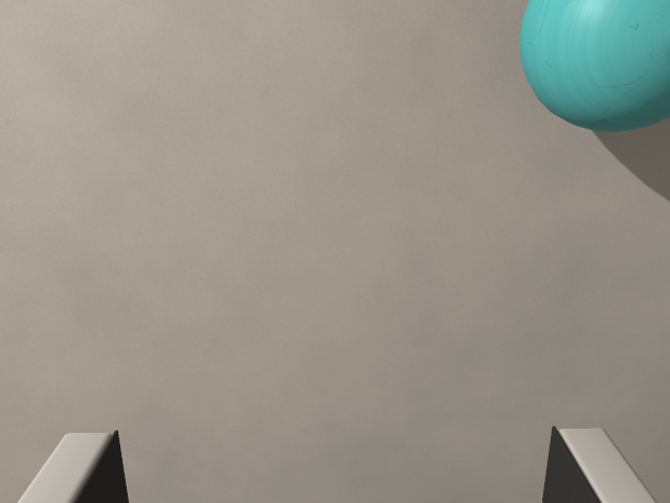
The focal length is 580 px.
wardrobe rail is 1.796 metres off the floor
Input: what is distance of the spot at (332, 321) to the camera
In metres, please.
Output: Looks like 0.235 m.
